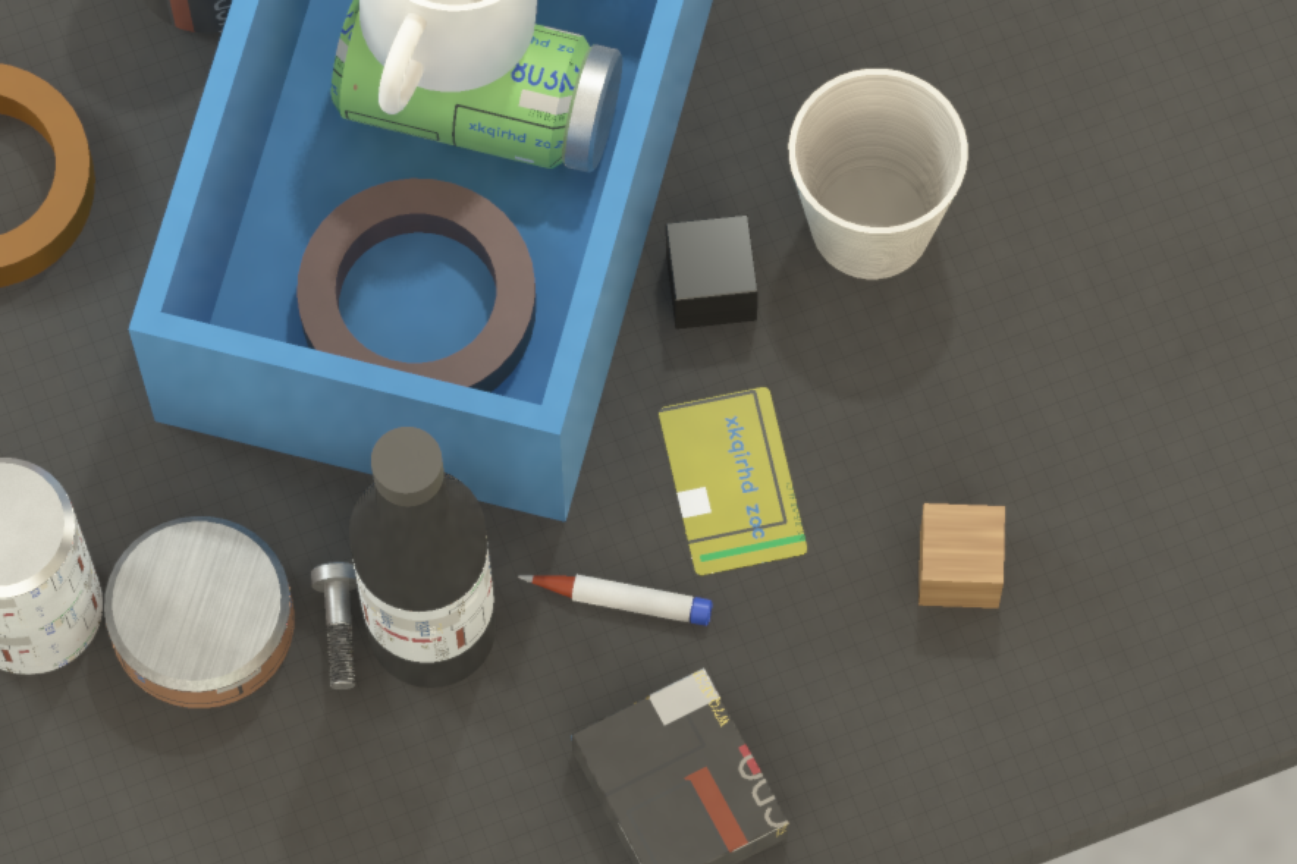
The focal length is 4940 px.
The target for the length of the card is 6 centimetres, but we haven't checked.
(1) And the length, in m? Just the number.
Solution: 0.08
